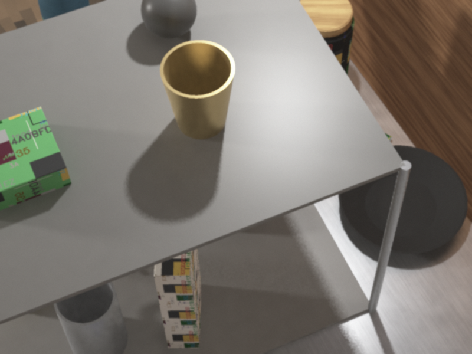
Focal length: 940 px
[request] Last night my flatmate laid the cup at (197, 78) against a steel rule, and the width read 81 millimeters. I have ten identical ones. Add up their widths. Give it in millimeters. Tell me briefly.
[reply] That would be 810 millimeters.
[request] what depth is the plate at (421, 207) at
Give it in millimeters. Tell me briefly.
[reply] The camera is separated from the plate at (421, 207) by 1571 millimeters.
